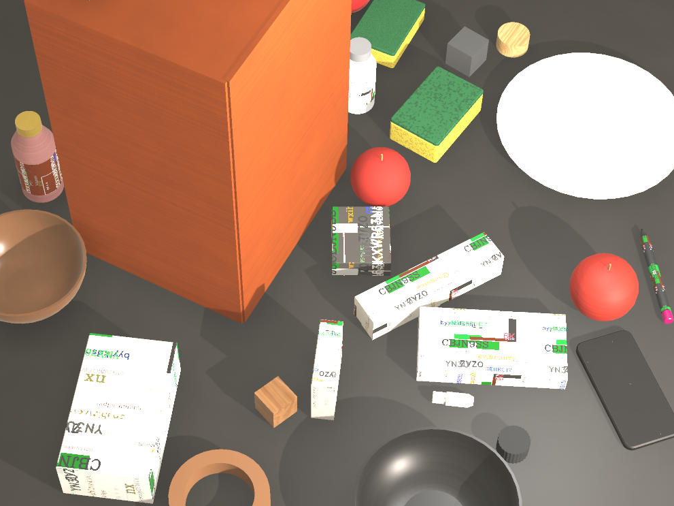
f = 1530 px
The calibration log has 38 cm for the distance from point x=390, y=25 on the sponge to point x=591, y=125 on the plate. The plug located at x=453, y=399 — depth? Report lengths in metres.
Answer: 2.22
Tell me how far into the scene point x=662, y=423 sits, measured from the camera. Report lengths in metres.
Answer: 2.21
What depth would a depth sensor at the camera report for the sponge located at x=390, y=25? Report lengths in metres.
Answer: 2.6
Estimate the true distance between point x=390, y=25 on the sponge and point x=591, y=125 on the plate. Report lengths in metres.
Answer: 0.38
